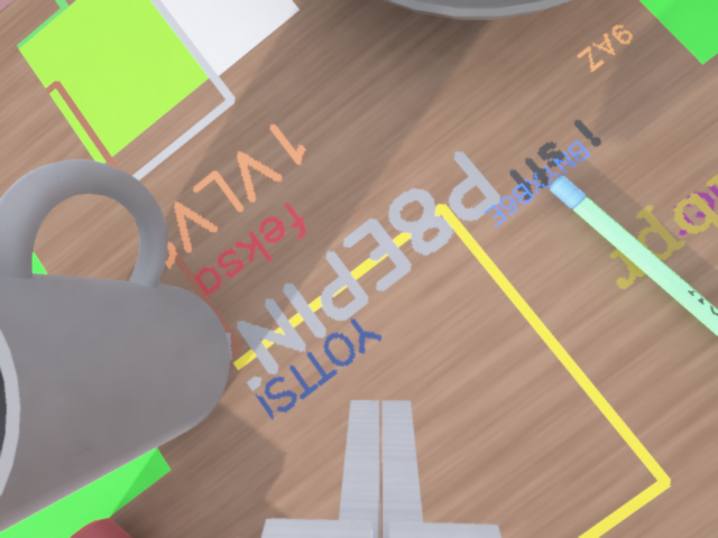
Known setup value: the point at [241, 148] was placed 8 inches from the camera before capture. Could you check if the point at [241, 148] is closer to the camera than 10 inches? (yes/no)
Yes.
